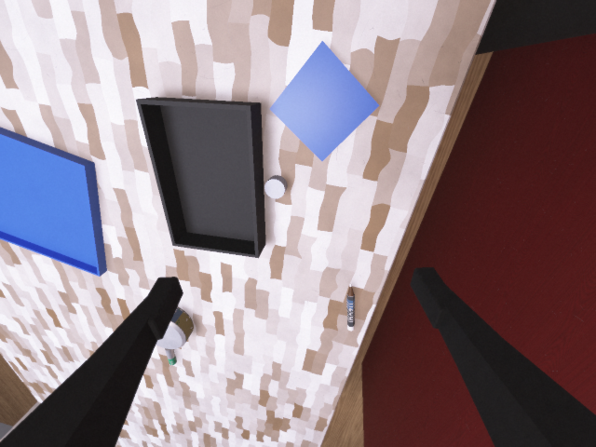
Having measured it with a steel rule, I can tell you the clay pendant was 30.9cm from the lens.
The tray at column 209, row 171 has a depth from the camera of 31.1cm.
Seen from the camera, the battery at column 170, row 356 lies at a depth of 51.8cm.
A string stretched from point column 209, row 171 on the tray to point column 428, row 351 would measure 79.2cm.
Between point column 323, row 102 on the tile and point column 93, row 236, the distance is 38.1cm.
